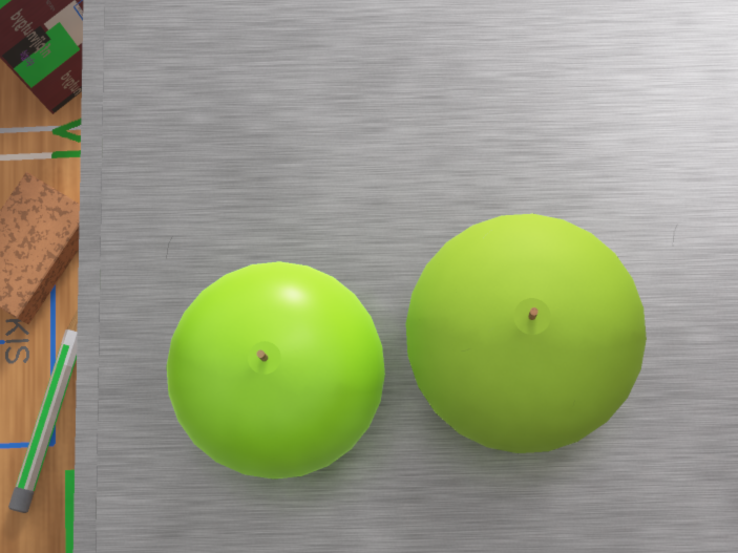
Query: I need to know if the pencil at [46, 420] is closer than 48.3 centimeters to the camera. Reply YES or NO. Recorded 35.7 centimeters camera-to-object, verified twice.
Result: YES
